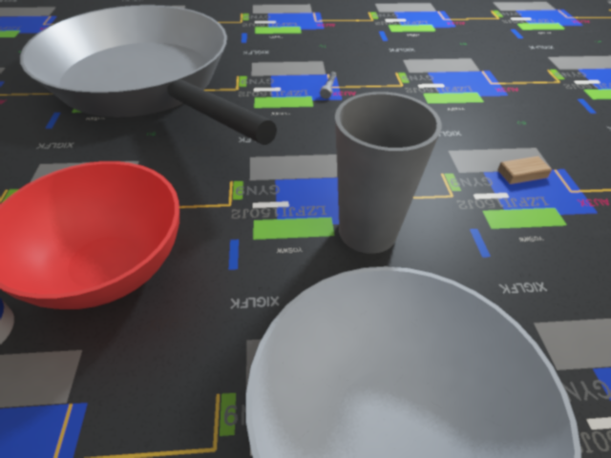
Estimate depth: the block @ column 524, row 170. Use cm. 42.7
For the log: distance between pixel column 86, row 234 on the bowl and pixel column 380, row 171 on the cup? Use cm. 25.2
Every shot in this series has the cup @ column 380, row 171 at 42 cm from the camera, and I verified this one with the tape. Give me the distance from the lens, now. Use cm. 42
